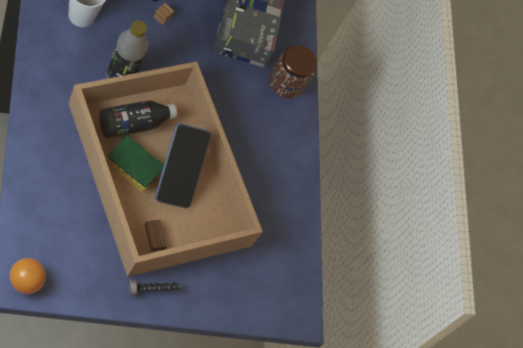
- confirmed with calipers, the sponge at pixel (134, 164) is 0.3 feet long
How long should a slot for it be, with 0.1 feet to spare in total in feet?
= 0.4
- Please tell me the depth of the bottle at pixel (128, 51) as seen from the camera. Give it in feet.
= 7.2
